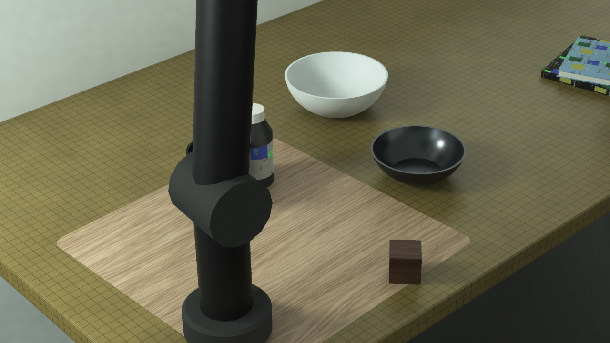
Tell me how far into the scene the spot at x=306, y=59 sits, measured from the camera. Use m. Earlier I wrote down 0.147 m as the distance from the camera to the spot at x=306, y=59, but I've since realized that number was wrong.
1.7
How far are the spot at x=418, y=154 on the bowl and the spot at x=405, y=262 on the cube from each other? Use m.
0.279
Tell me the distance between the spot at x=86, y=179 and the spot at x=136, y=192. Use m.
0.078
